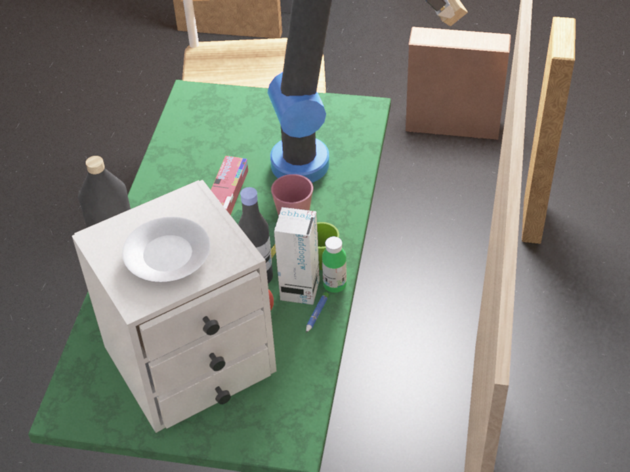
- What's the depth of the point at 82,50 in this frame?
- About 4.1 meters
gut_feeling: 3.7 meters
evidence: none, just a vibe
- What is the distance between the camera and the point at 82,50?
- About 4.1 meters
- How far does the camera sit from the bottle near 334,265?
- About 2 meters
